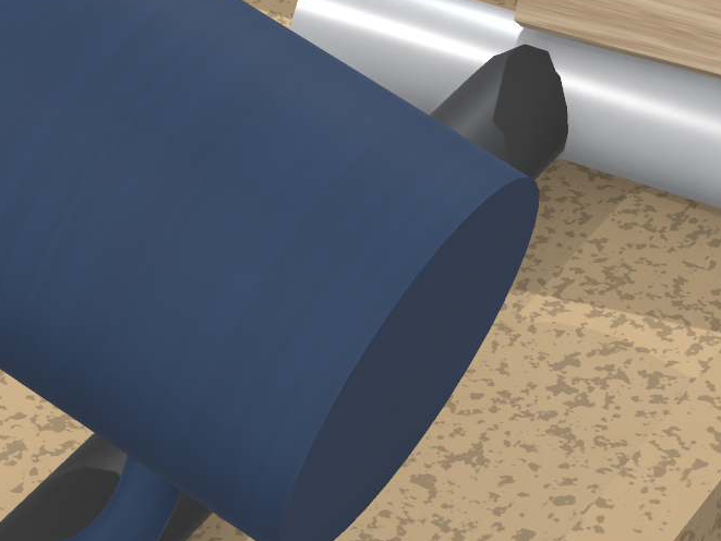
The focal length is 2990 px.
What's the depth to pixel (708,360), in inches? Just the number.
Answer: 22.7
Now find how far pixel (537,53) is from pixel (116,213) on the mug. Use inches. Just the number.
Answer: 7.7
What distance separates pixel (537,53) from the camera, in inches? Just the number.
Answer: 24.5
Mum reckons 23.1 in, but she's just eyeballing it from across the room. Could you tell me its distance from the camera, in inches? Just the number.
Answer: 24.5
